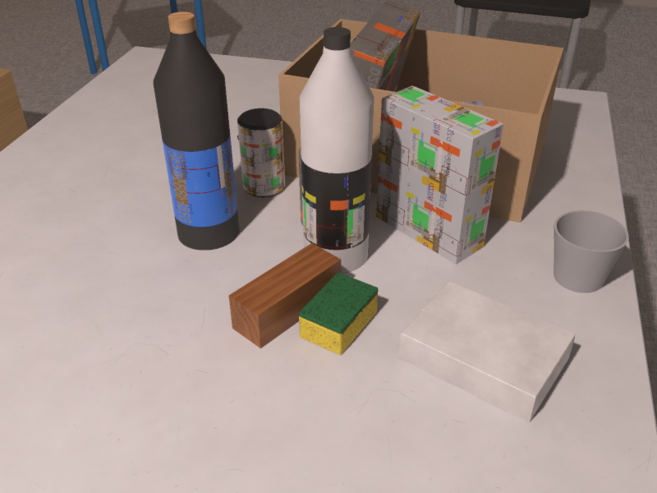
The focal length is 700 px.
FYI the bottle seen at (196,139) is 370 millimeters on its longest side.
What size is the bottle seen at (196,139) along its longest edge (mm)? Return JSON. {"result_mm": 370}
